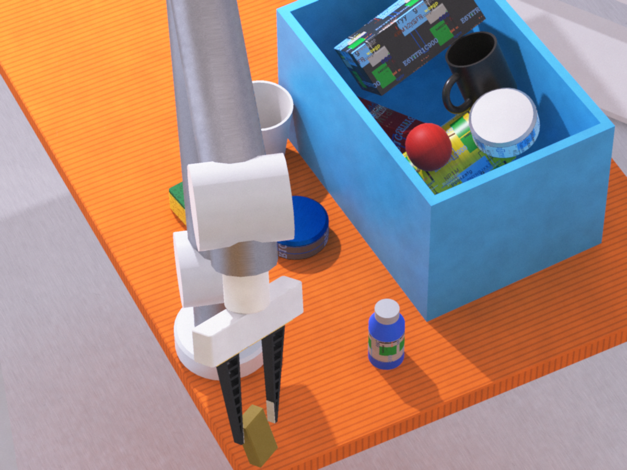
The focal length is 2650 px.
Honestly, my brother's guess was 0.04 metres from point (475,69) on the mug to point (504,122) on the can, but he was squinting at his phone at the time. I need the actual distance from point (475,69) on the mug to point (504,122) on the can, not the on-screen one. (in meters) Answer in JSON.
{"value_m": 0.08}
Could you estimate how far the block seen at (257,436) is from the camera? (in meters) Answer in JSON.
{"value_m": 2.9}
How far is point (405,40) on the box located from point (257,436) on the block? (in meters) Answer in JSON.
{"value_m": 0.64}
